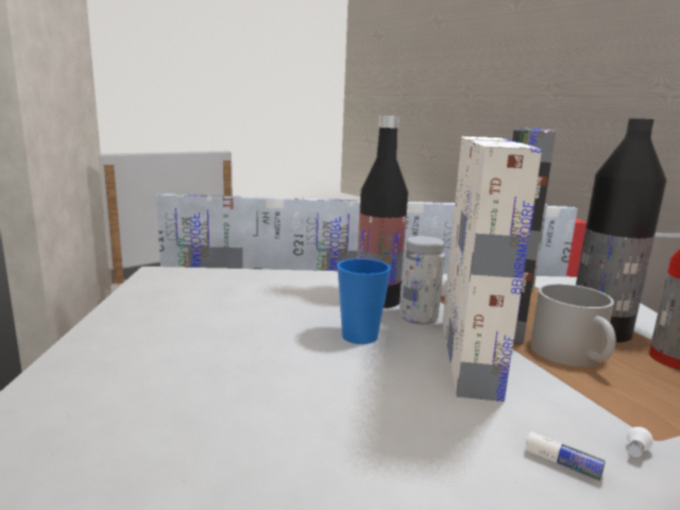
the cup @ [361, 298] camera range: 65.9 cm
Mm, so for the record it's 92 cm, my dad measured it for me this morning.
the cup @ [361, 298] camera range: 92 cm
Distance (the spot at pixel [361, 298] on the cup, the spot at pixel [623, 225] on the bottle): 51.4 cm
